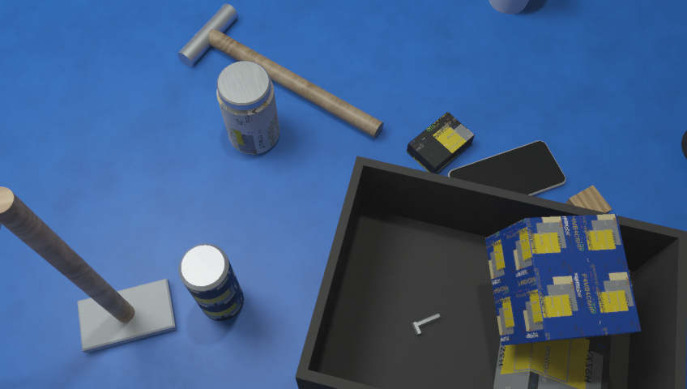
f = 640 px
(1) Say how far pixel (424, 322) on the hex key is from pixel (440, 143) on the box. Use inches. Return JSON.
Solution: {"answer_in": 9.6}
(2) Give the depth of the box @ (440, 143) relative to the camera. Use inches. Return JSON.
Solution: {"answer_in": 34}
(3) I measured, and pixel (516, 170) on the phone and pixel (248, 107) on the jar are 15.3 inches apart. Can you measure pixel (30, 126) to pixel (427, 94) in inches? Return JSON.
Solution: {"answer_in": 23.3}
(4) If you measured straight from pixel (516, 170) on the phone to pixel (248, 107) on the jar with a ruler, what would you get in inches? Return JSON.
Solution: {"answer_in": 15.3}
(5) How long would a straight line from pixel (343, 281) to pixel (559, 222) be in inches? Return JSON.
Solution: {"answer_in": 11.9}
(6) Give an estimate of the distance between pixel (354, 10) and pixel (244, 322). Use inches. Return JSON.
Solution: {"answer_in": 21.2}
